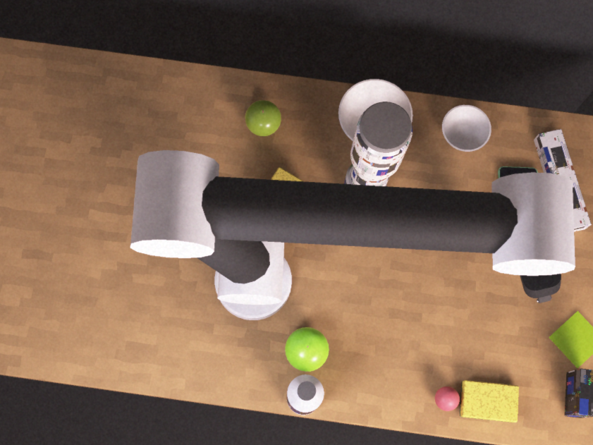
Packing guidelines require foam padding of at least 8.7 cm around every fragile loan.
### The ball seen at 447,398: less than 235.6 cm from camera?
yes

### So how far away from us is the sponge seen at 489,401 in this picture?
167.8 cm

